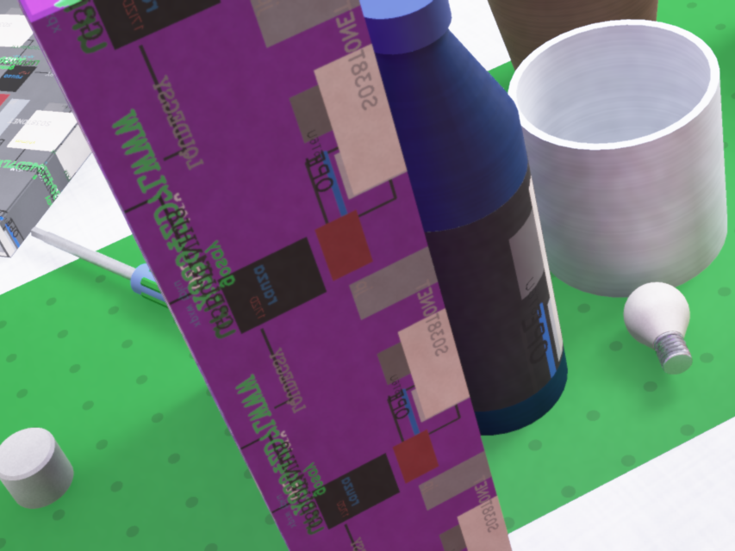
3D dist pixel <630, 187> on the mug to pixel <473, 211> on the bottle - 9.6 centimetres
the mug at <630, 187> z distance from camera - 48.7 centimetres
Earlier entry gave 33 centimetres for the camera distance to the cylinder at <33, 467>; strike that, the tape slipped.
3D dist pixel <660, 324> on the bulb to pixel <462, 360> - 8.1 centimetres
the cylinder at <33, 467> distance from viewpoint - 50.9 centimetres
